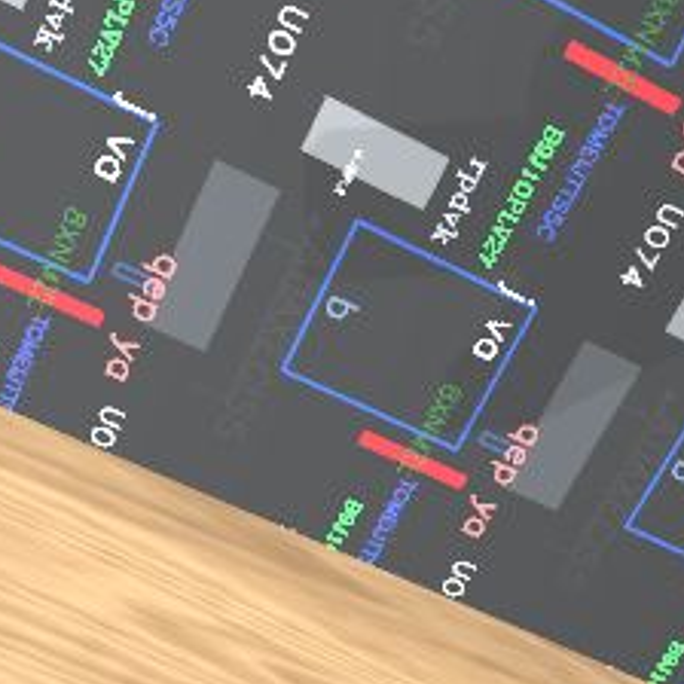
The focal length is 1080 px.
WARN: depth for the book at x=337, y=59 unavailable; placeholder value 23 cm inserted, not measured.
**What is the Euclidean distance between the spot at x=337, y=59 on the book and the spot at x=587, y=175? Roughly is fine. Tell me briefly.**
Estimated: 5 cm.

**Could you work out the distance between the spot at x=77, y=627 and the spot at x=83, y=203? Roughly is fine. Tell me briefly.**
My estimate is 10 cm.

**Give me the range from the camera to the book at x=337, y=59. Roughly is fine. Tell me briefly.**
19 cm, roughly.

